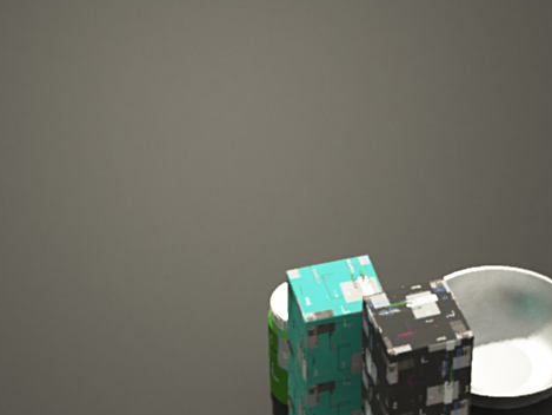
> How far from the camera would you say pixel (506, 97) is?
2.51 m
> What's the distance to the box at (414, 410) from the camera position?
1.97 m
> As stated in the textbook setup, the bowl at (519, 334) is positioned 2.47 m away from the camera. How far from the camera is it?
2.47 m
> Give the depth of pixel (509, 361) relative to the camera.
2.45 m
